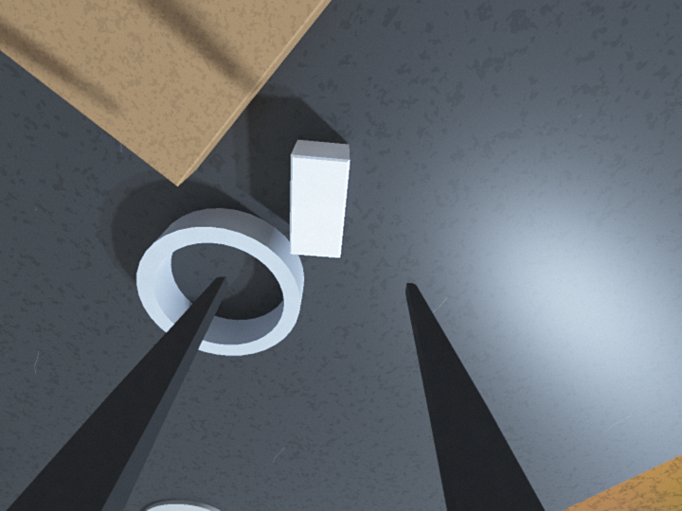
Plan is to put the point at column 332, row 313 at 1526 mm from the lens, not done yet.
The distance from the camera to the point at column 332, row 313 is 250 mm.
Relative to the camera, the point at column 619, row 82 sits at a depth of 173 mm.
